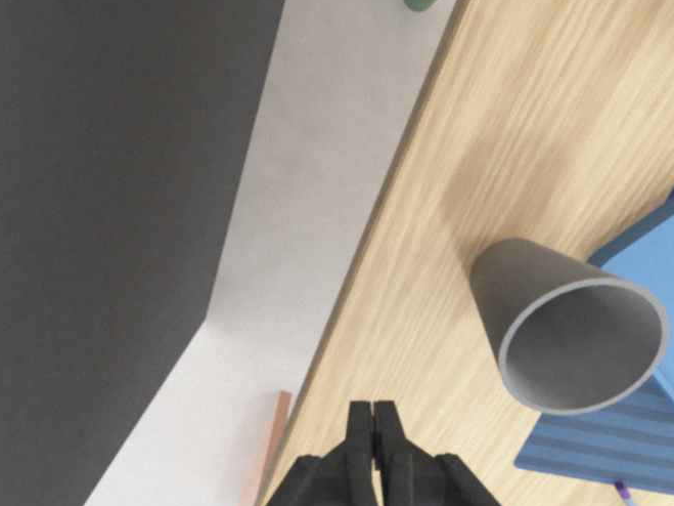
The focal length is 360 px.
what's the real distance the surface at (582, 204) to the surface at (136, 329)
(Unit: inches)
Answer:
roughly 28.4 in
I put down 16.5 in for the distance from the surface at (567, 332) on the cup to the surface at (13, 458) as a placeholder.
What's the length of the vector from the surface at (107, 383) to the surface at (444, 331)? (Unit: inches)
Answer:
roughly 24.9 in
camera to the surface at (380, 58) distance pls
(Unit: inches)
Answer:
roughly 39.5 in
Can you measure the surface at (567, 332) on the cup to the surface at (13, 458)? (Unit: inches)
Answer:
roughly 23.2 in
